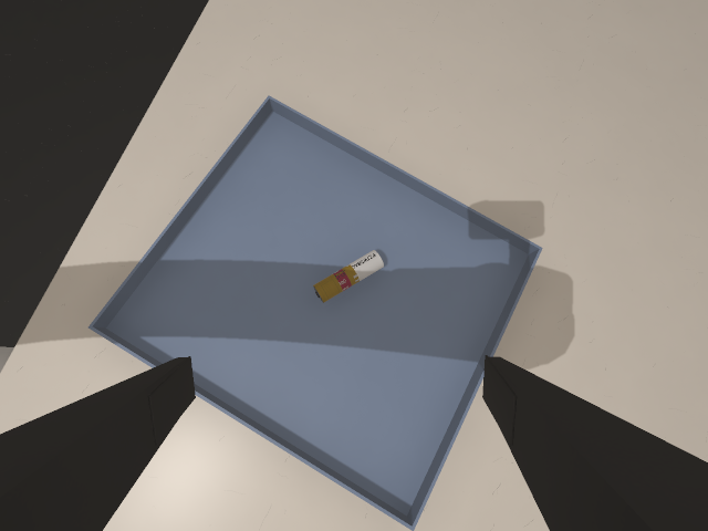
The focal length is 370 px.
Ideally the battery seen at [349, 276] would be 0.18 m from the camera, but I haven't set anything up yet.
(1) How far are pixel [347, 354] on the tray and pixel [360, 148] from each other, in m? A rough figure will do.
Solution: About 0.19 m, straight-line.
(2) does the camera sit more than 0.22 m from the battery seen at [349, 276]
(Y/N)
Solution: Y.
